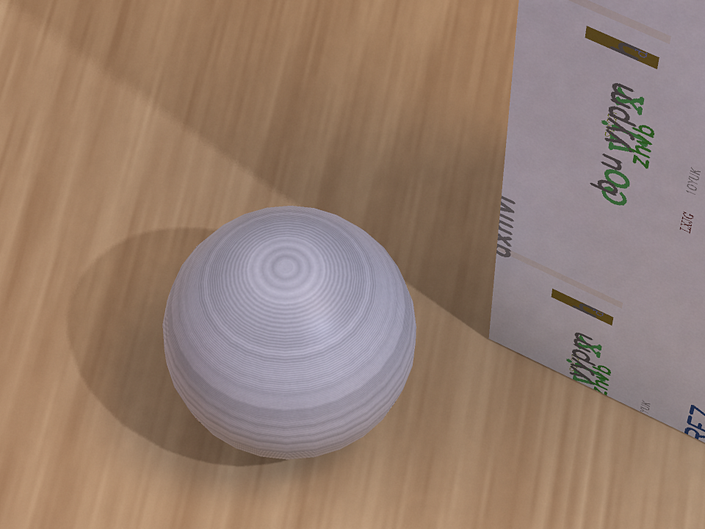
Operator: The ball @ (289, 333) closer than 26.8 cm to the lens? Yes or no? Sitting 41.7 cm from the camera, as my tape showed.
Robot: No
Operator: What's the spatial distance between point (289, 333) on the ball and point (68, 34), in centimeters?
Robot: ~11.7 cm
